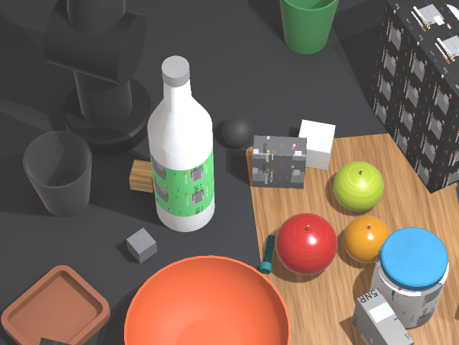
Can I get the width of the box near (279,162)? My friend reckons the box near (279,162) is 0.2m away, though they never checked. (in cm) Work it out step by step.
Depth: about 146.6 cm
Endpoints: (252, 161), (304, 163)
Apparent span = sqrt((304 - 252)^2 + (163 - 161)^2) = 52 px
Focal length: about 1150 px
Actual span = depth * apparent span / focal length = 146.6 * 52 / 1150 = 6.6 cm
